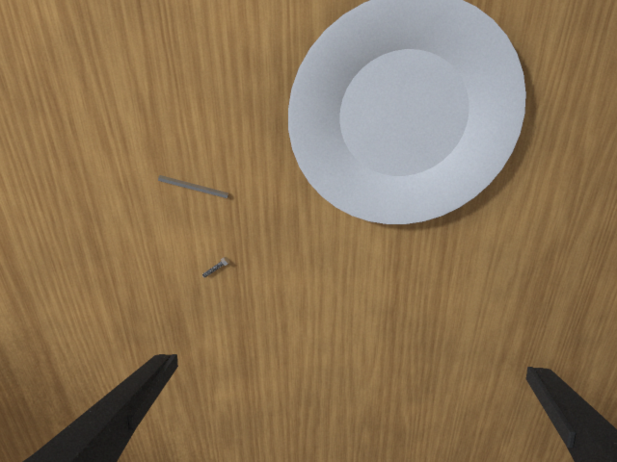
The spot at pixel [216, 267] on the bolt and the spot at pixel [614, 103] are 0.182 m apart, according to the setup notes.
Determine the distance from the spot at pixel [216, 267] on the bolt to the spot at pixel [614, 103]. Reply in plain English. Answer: Measured point to point, the spot at pixel [216, 267] on the bolt and the spot at pixel [614, 103] are 0.182 m apart.
